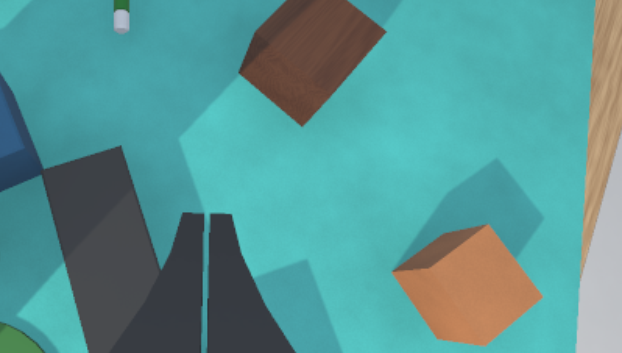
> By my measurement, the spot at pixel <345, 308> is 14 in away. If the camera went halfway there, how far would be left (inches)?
That would be 7 in.
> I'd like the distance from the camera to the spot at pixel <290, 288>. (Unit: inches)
The camera is 13.7 in from the spot at pixel <290, 288>.
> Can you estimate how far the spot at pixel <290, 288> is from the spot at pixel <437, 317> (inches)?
I get 3.6 in.
